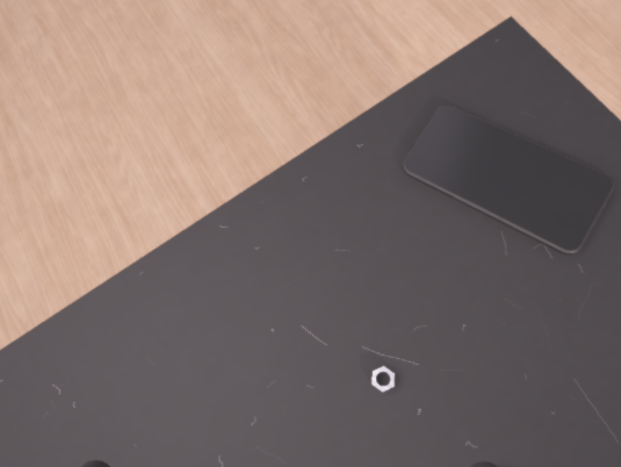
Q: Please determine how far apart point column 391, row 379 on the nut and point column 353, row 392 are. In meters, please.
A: 0.032 metres
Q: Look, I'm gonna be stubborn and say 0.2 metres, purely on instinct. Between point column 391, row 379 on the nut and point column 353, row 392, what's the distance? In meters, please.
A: 0.032 metres
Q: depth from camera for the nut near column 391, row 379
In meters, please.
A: 0.387 metres
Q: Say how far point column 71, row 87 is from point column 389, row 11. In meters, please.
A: 1.081 metres
